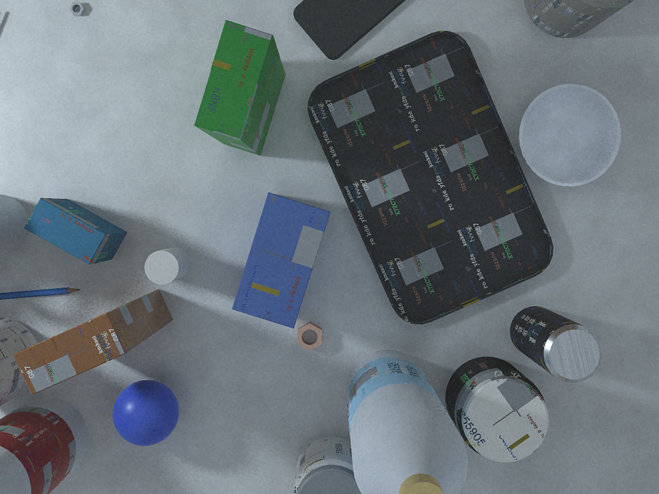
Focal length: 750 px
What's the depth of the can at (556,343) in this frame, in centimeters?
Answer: 66.4
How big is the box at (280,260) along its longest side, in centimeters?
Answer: 11.8
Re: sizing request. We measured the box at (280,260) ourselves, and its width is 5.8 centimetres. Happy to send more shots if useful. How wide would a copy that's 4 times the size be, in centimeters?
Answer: 23.2
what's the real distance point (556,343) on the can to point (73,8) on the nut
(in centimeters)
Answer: 55
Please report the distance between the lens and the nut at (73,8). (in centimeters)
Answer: 72.7
